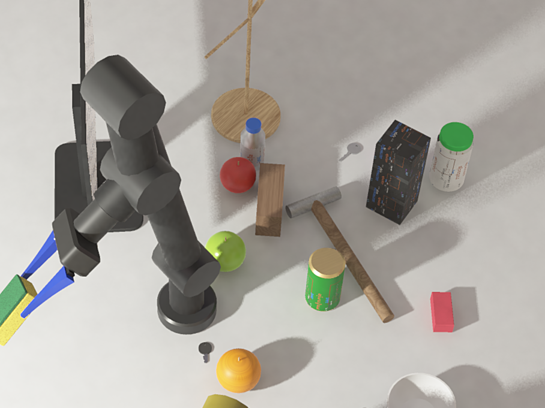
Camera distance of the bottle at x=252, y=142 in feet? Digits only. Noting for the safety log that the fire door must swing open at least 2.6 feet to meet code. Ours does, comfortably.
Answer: 8.8
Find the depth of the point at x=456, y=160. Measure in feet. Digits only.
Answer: 8.7
